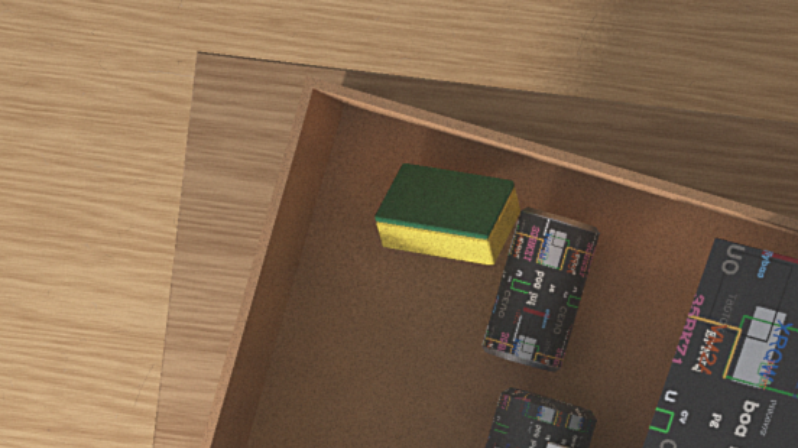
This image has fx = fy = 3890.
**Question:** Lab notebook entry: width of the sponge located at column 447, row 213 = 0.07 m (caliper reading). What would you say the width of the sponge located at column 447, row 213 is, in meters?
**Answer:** 0.07 m

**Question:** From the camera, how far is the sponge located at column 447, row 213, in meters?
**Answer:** Roughly 3.04 m

